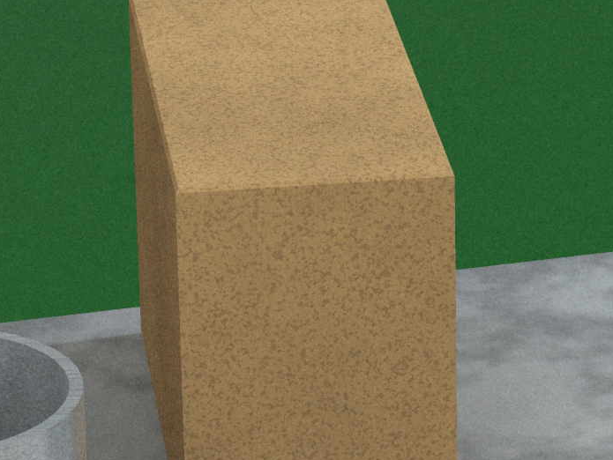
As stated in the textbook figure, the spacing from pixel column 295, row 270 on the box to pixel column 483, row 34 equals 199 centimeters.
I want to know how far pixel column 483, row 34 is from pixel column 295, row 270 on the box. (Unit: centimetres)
199
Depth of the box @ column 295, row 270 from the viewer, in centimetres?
92.9
